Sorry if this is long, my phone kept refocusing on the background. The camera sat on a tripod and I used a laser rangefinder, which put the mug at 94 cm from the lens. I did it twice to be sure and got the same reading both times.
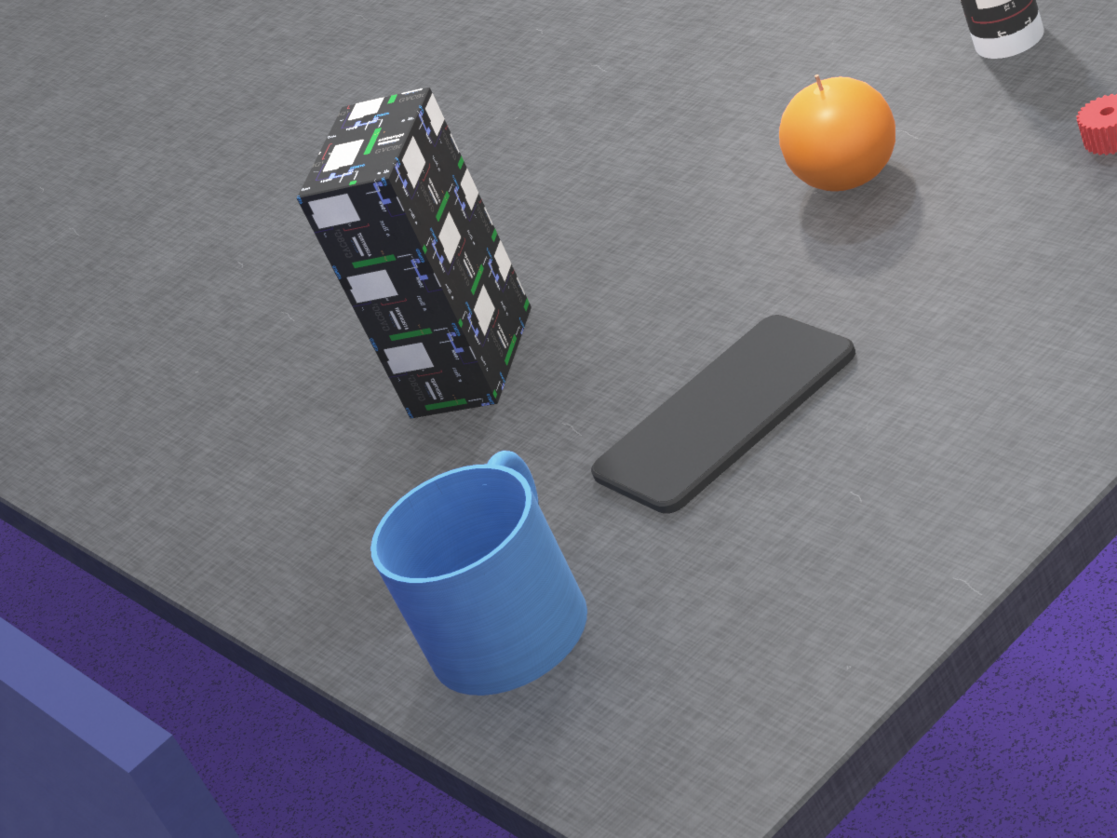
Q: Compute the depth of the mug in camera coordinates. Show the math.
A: Distance from the camera ≈ 94.0 cm (as stated)
Answer: 94.0 cm
